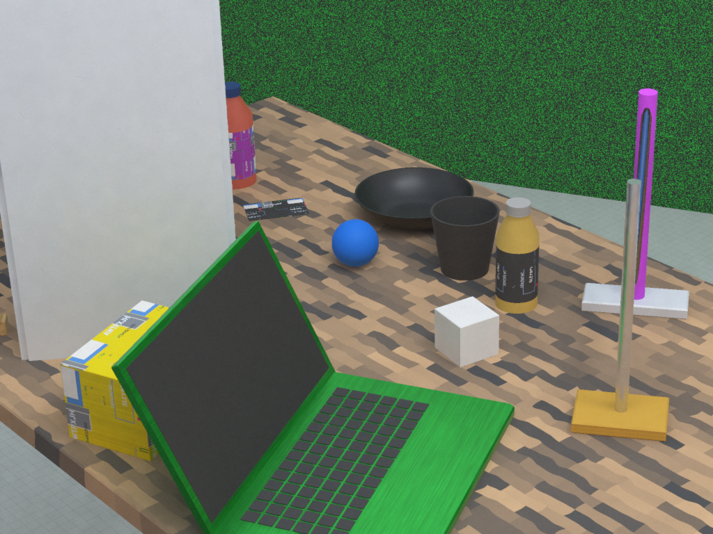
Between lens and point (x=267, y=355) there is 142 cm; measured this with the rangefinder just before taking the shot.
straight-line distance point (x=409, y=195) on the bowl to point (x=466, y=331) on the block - 36 cm
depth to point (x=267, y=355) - 142 cm
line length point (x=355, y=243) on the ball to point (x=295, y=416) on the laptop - 30 cm
